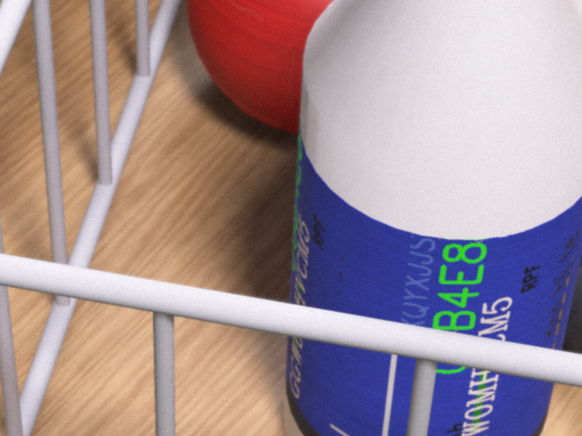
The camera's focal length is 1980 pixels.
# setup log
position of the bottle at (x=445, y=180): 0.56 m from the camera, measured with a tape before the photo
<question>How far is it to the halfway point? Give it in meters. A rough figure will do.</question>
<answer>0.28 m</answer>
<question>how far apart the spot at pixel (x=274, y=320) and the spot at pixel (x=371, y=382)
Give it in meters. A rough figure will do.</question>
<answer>About 0.13 m</answer>
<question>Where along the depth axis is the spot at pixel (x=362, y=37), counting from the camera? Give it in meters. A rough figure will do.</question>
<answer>About 0.56 m</answer>
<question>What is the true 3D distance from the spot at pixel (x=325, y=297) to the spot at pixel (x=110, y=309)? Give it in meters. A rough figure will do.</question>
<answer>About 0.15 m</answer>
